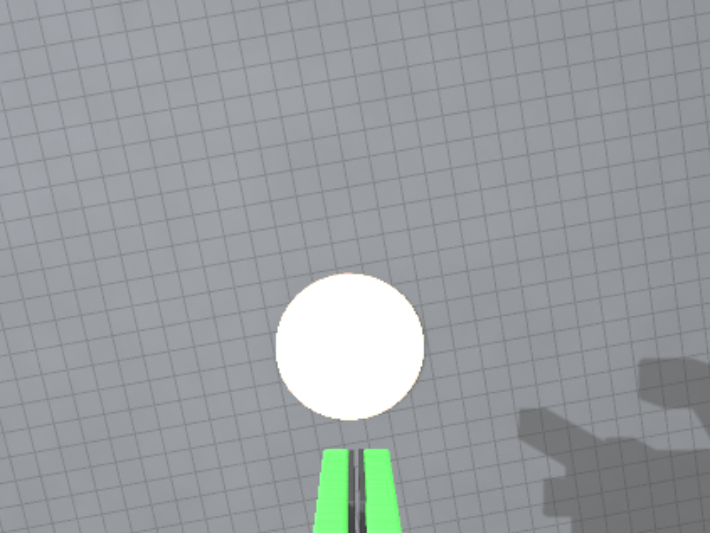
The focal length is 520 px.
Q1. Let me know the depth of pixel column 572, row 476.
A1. 36 cm

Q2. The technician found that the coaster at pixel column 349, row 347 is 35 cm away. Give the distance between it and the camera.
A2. 35 cm

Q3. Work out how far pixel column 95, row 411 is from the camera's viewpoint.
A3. 35 cm

